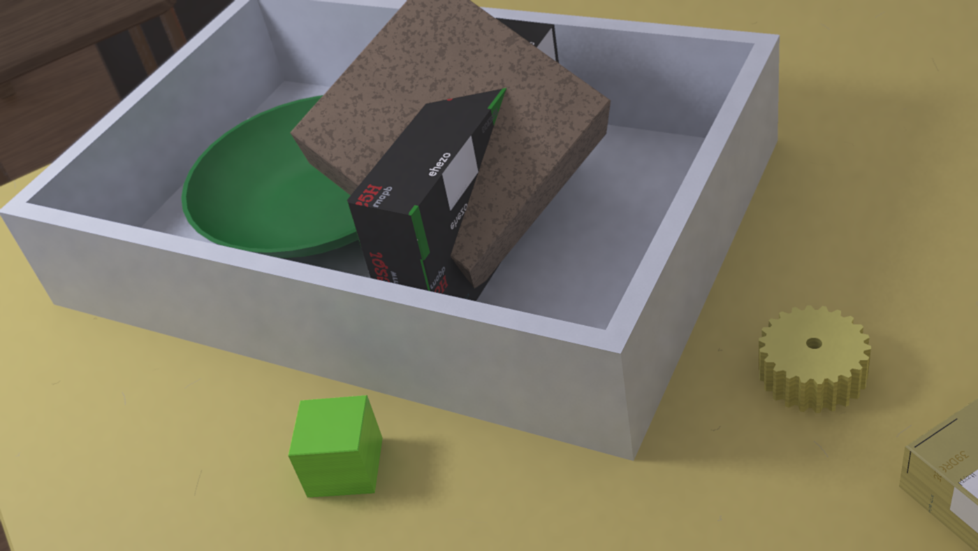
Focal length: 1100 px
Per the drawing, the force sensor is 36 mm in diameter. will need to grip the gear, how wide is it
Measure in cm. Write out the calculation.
Distance from the camera ≈ 52.1 cm
Endpoints: (758, 359), (869, 359)
Size in the image = 869 − 758 = 111 px
True size = distance from the camera × size in the image / focal length = 52.1 × 111 / 1100 = 5.3 cm
